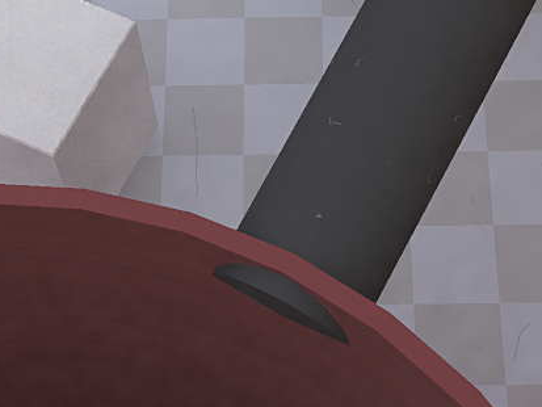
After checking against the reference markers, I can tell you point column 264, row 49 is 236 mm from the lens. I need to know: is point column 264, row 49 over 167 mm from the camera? Yes
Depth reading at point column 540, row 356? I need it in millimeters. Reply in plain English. It's 210 mm away.
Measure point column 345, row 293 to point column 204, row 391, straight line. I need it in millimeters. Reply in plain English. It comes to 53 mm.
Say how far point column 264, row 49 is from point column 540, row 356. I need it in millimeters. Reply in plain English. I get 71 mm.
